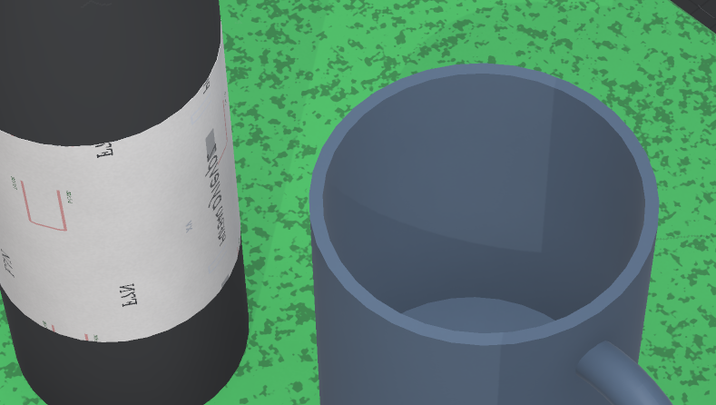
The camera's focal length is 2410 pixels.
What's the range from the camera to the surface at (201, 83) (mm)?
512
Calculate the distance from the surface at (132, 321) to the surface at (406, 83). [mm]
85
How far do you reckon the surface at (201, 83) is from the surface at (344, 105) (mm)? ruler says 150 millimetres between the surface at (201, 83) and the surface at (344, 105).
150
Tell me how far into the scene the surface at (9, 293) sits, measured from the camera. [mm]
572
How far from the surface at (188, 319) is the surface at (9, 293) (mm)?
43
